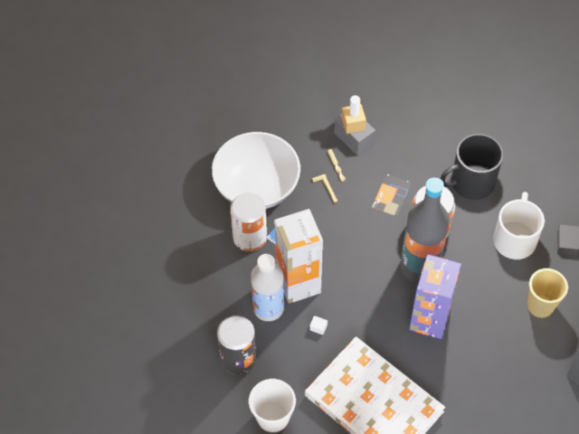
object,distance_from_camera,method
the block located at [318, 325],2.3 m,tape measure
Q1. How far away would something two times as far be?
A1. 4.6 m

